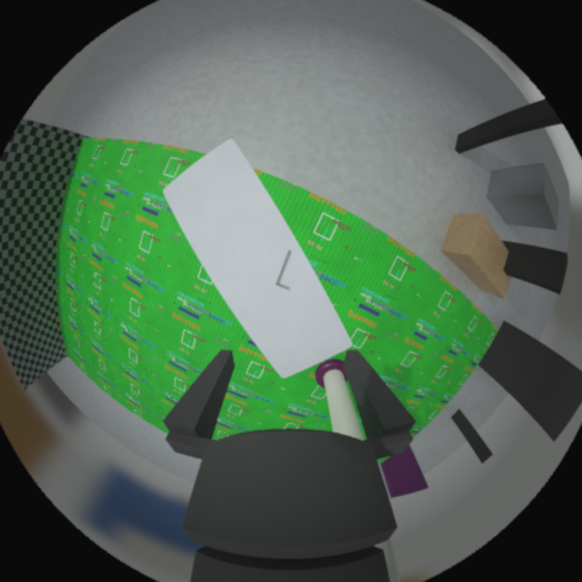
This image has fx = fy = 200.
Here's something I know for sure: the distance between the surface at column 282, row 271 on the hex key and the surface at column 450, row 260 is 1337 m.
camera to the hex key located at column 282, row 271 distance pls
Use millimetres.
Roughly 404 mm from the viewpoint.
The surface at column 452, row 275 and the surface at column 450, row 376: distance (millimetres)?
Close to 944 mm.
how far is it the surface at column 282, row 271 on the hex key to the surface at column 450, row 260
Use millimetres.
1337 m can't be right. It looks like about 1337 mm.
